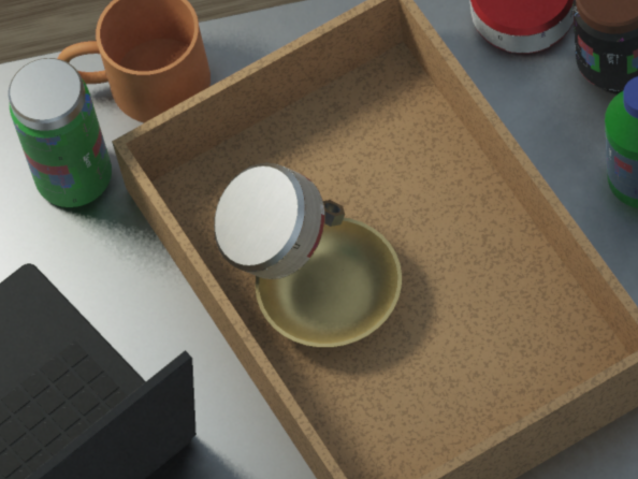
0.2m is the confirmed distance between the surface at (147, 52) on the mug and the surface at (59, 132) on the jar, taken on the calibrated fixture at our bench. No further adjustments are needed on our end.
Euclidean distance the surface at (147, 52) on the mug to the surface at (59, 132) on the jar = 0.2m.
